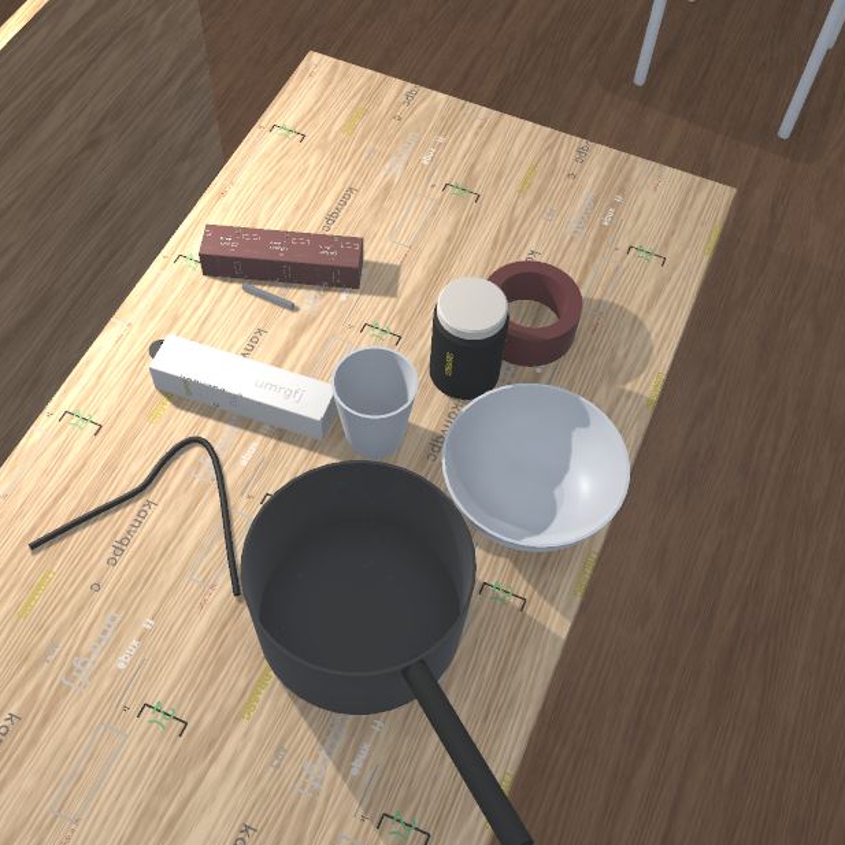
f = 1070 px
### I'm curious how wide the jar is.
Approximately 0.073 m

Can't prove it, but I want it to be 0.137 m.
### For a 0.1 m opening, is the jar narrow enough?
Yes

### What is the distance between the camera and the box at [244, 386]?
Approximately 1.086 m

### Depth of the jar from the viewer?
Approximately 1.04 m

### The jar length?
Approximately 0.128 m

